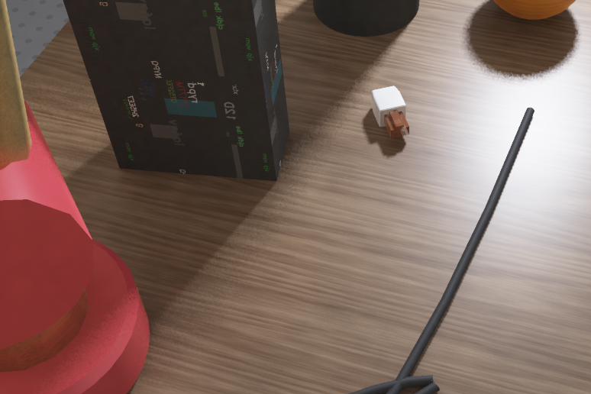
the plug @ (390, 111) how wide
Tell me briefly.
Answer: Somewhere near 0.8in.
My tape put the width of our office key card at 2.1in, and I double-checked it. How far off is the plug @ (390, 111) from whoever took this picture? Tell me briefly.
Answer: 20.9in, roughly.
